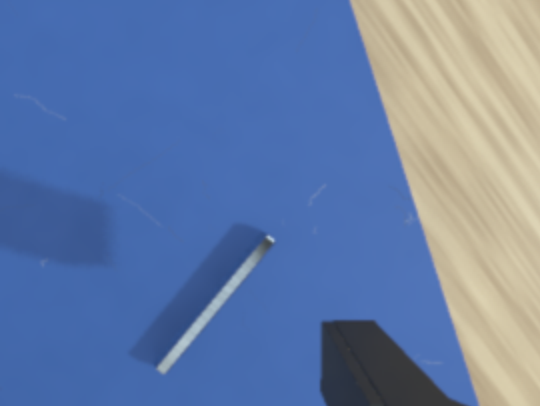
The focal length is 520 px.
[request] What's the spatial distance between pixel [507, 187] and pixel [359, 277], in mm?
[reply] around 48 millimetres
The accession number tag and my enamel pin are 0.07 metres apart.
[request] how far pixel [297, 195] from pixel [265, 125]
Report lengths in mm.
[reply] around 21 millimetres
